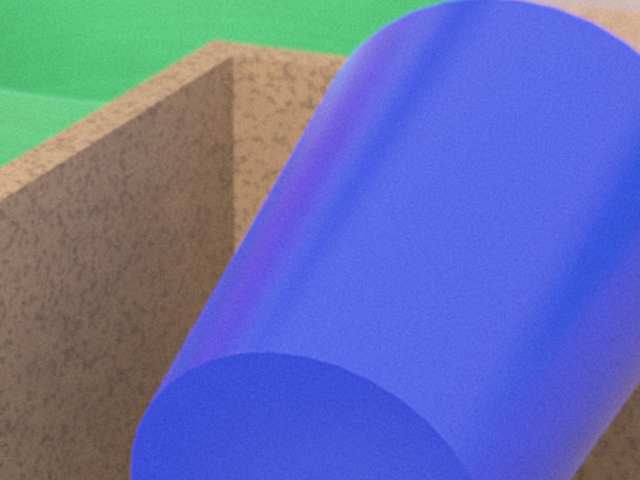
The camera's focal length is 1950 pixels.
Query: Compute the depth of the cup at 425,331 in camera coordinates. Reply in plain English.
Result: It's roughly 27 centimetres from the lens.
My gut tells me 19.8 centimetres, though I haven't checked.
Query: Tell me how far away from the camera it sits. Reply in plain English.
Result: 27 centimetres.
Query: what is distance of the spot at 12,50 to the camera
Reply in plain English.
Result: Around 59.1 centimetres.
